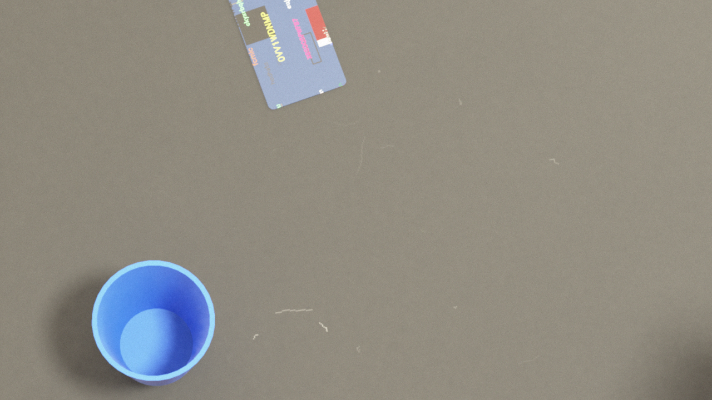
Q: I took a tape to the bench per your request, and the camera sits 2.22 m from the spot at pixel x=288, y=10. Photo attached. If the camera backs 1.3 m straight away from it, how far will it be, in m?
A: 3.52
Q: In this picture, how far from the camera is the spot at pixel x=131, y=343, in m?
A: 2.15
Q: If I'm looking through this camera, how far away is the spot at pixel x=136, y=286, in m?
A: 2.11
